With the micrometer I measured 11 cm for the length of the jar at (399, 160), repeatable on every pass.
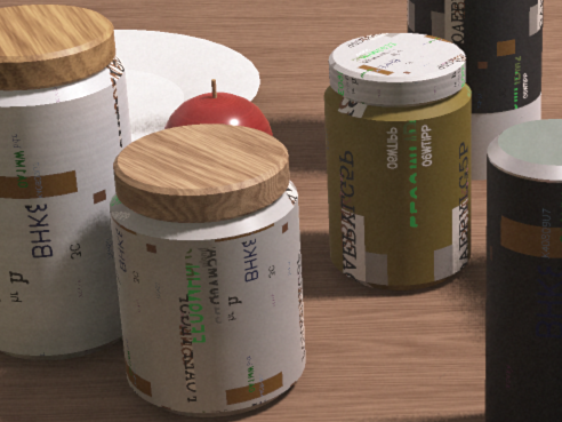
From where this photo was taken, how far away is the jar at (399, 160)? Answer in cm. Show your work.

True size: about 11.0 cm (given)
Edge pixels: (398, 33), (398, 289)
Apparent size = 289 - 33 = 256 px
Focal length: about 1580 px
Distance = focal length * true size / apparent size = 1580 * 11.0 / 256 = 67.9 cm
